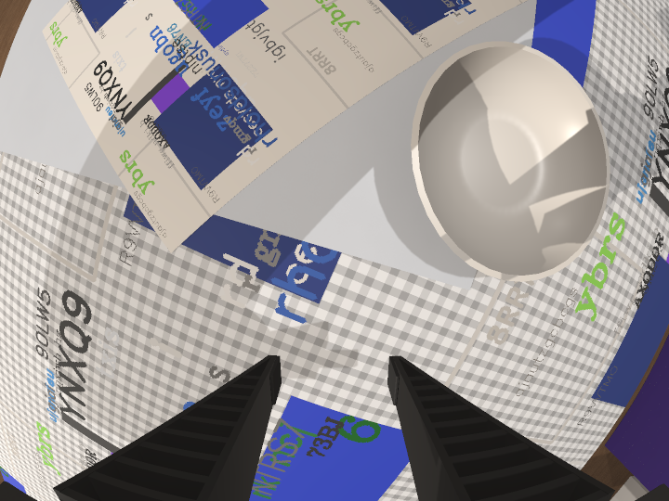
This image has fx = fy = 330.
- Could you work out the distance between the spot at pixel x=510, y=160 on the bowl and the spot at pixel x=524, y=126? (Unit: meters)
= 0.023
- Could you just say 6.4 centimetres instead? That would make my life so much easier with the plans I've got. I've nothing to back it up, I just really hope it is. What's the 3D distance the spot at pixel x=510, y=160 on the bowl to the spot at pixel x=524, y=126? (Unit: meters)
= 0.023
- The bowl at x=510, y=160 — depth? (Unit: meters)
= 0.156
